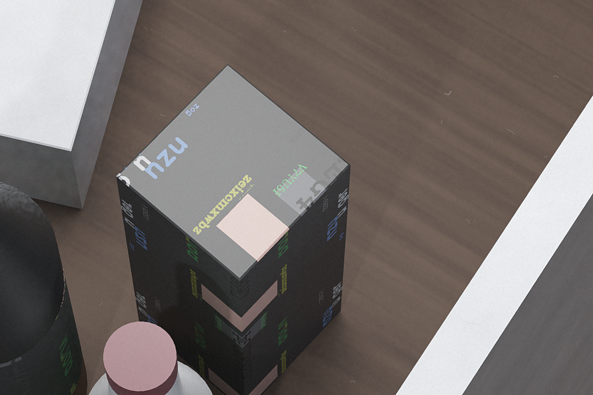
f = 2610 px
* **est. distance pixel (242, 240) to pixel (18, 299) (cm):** 9.9
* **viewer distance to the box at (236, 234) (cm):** 112.5
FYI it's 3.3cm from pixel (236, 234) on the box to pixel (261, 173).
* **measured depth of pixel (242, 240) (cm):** 122.2
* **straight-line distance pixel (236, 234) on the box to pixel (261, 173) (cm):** 3.3
